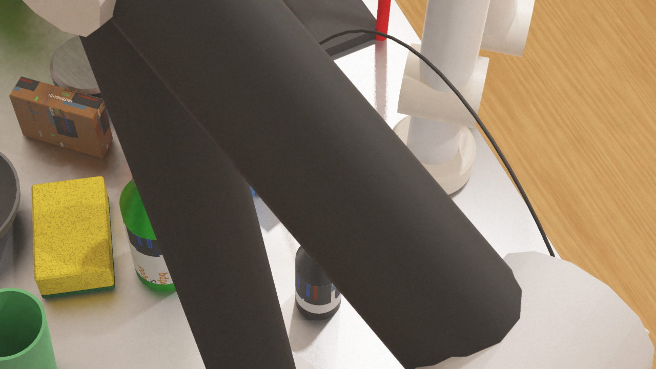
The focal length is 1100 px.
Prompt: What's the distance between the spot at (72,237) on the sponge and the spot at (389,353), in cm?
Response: 32.2 cm.

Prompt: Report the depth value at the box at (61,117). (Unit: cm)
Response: 111 cm.

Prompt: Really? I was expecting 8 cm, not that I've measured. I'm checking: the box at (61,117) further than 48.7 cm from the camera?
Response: Yes.

